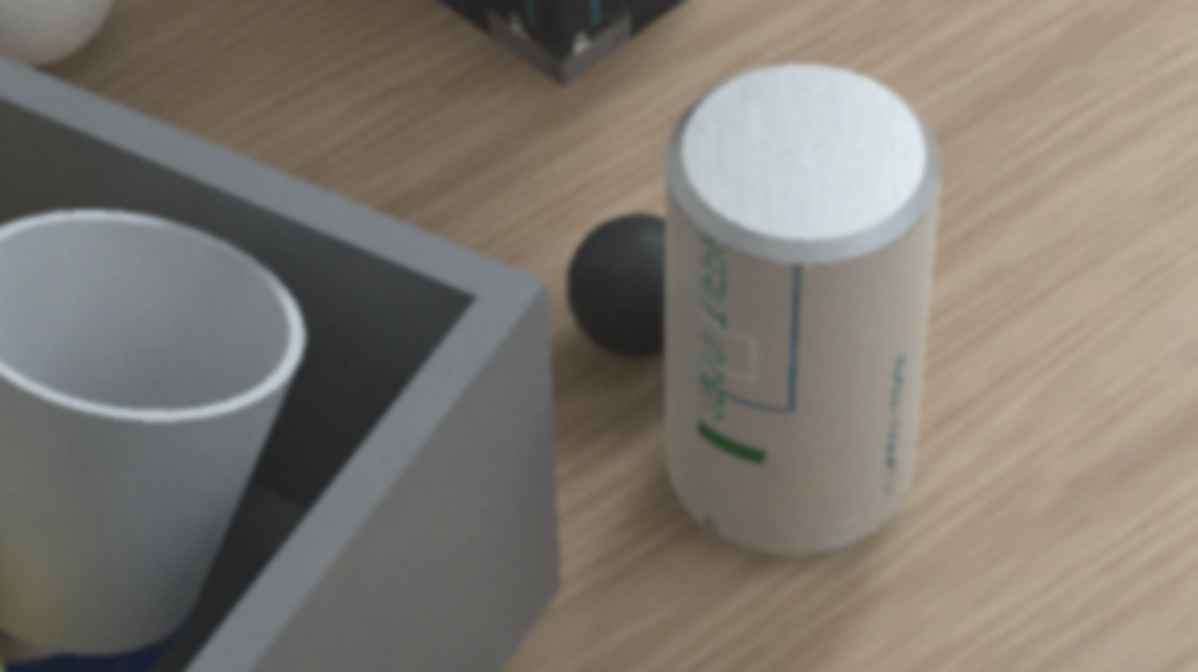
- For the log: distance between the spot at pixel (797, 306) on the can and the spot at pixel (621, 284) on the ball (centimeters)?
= 10.5
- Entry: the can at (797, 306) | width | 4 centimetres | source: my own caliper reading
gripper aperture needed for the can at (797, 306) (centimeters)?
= 4
